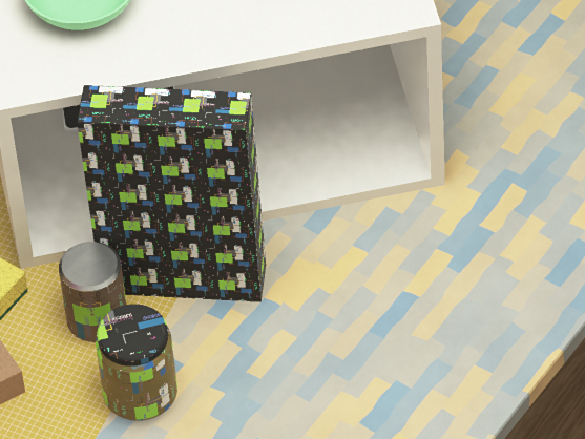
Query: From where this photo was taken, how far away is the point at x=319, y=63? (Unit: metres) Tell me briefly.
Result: 4.8 m from the camera.
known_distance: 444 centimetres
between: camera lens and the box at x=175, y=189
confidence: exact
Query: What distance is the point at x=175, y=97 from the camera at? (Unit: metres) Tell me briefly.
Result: 4.38 m.
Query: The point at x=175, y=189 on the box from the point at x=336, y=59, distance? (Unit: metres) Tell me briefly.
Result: I get 0.45 m.
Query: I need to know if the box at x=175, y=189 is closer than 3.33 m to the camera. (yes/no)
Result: no
